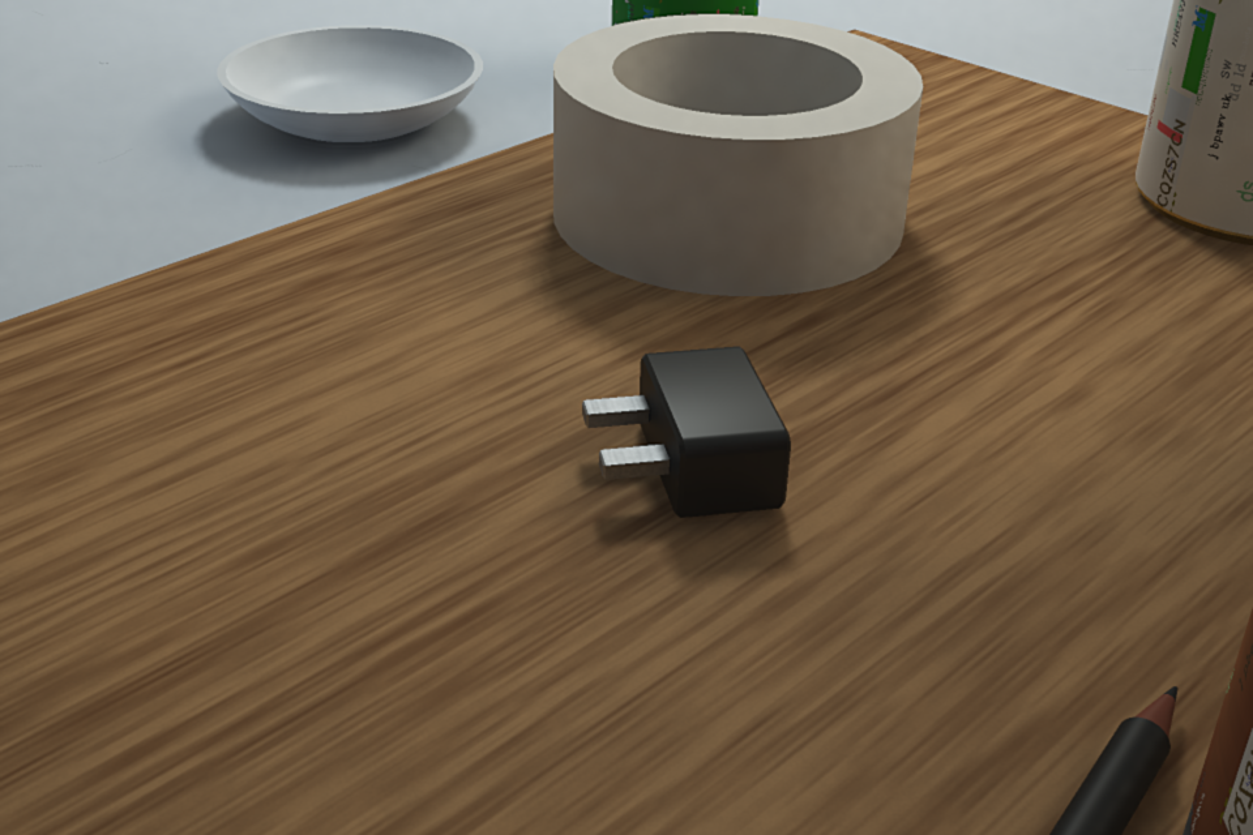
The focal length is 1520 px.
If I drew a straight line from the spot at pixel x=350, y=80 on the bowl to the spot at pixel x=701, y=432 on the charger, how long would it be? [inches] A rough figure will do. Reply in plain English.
Somewhere around 12in.

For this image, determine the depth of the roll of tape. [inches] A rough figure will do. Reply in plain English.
That's 17in.

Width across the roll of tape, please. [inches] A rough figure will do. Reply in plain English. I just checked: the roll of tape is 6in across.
6in wide.

